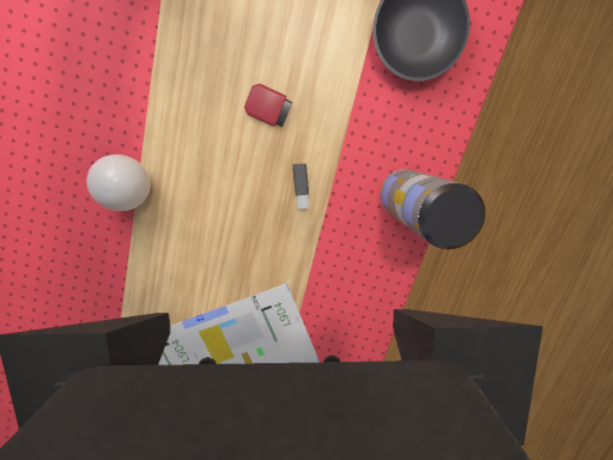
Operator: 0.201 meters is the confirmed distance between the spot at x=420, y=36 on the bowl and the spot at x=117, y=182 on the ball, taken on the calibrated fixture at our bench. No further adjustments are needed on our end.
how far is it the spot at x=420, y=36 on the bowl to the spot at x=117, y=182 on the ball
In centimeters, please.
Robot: 20.1 centimeters.
